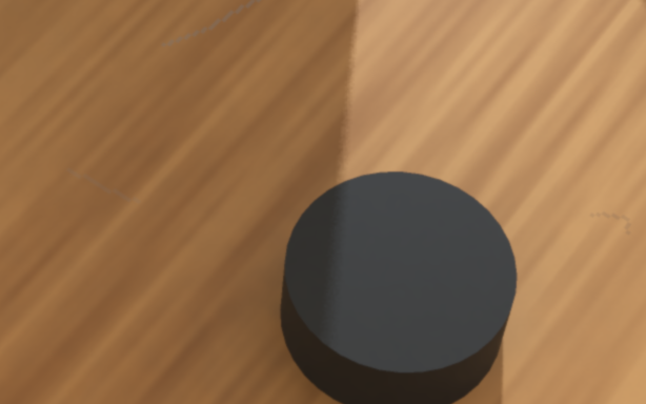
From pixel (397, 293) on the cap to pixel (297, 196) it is 3.6 centimeters.
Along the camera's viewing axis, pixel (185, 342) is 32.2 centimeters out.
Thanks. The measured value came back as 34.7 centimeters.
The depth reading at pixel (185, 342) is 34.7 centimeters.
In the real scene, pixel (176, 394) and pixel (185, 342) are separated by 1 centimeter, point to point.
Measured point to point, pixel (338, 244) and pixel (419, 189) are 1.9 centimeters apart.
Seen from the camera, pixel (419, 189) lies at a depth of 34.7 centimeters.
